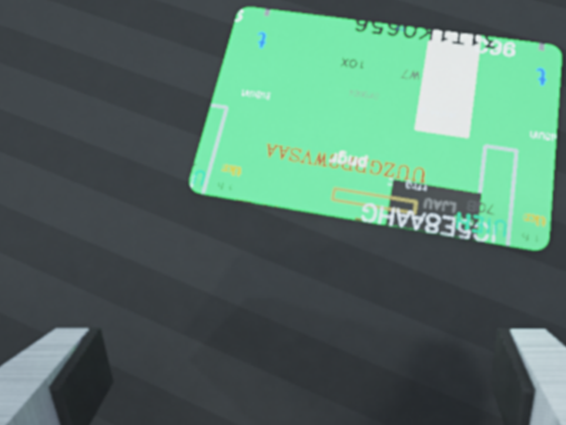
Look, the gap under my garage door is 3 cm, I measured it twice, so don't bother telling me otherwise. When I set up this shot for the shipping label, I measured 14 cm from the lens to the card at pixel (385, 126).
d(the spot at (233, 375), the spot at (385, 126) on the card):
7.5 cm.
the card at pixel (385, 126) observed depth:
14 cm.
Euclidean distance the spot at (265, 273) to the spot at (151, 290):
3 cm.
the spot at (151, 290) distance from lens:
13.9 cm.
